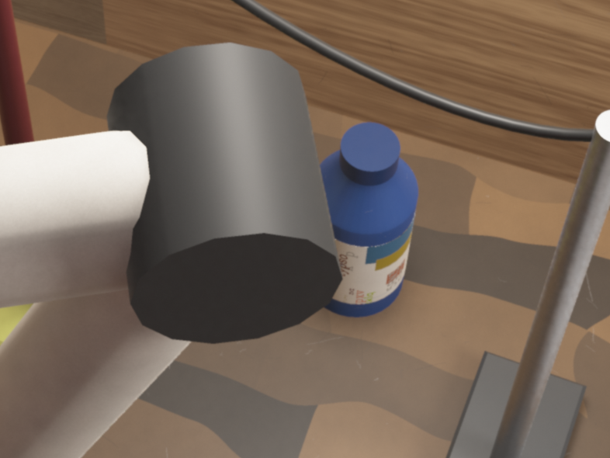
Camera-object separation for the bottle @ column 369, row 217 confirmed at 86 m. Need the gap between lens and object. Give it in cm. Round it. About 86 centimeters, going by the photo. Is 86 m a typo?
